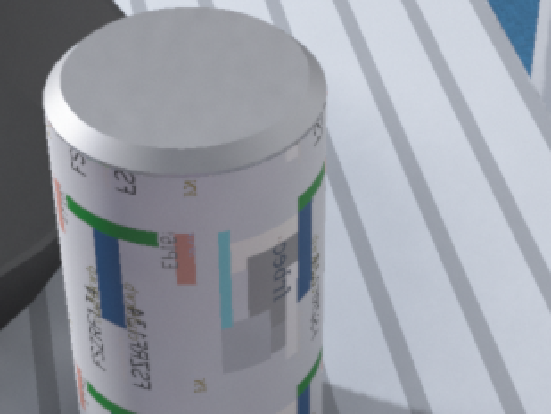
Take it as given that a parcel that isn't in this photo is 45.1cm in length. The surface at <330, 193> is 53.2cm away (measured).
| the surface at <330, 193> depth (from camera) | 53.2cm |
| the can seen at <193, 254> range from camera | 36.2cm |
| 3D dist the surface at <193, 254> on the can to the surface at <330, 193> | 17.4cm |
